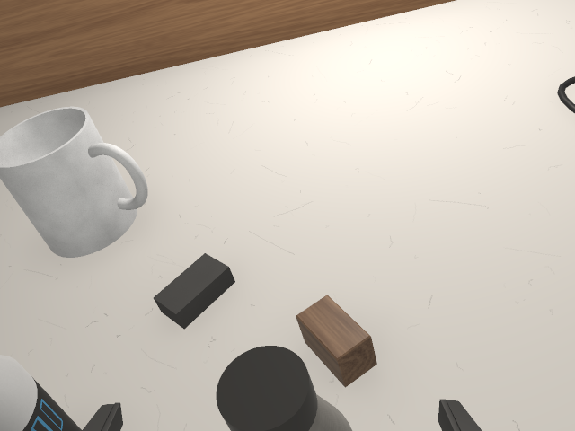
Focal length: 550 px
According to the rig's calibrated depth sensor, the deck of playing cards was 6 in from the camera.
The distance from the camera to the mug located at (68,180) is 17.2 in.
